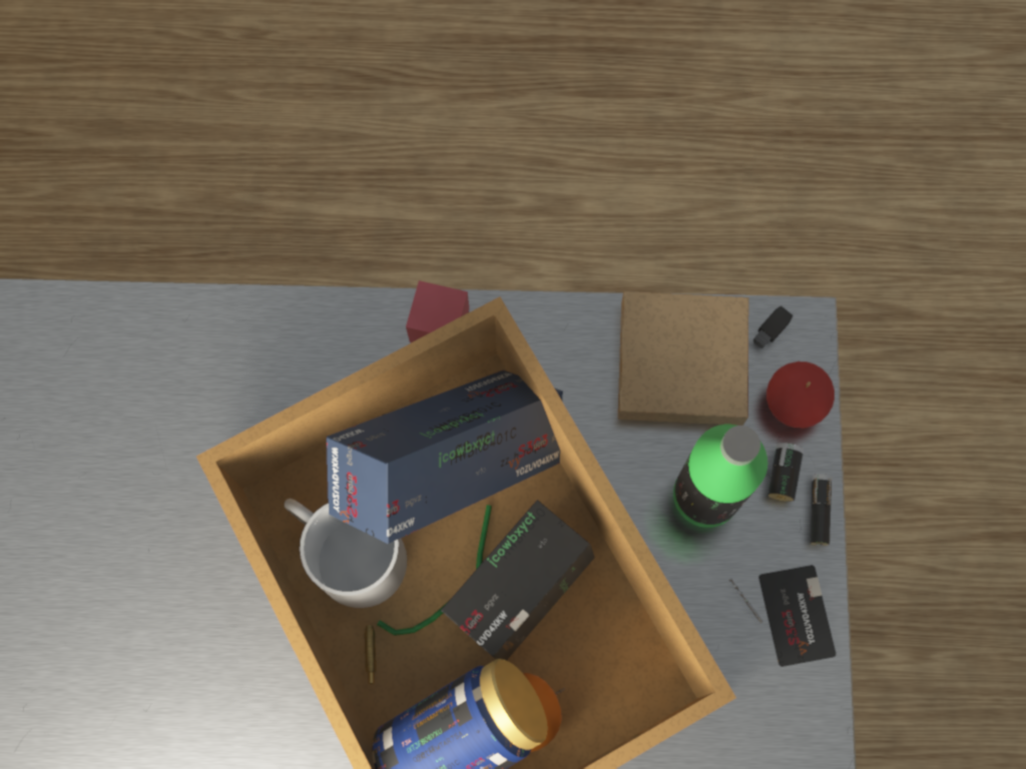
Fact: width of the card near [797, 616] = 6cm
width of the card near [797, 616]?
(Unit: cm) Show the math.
Physical span ~ 6.0 cm (given)
No estimate is needed, so the answer is 6.0 cm.
